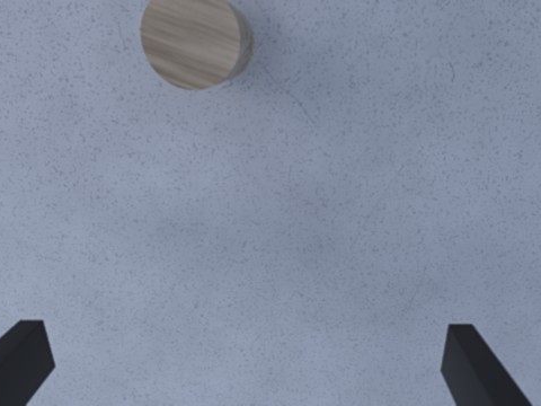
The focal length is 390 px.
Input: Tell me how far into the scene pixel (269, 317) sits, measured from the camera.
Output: around 21.8 cm
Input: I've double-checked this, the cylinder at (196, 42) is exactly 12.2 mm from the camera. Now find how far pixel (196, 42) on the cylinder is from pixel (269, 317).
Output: around 15 cm
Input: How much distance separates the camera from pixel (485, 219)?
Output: around 19.1 cm
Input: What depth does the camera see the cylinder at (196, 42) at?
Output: It looks closer to 12.2 cm, so I'd double-check that 12.2 mm.
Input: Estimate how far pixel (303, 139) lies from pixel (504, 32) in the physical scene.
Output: around 9.5 cm
